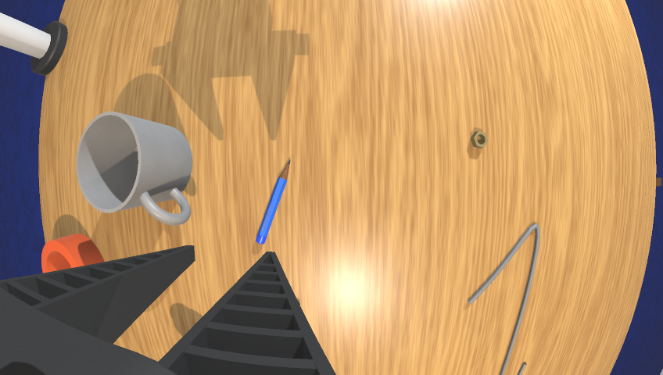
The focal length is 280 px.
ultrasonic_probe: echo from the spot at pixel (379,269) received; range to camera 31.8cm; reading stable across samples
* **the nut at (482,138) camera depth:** 30.6cm.
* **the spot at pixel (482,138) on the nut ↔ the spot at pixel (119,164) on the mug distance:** 44.4cm.
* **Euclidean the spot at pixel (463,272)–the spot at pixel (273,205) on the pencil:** 24.8cm.
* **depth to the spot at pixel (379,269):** 31.8cm.
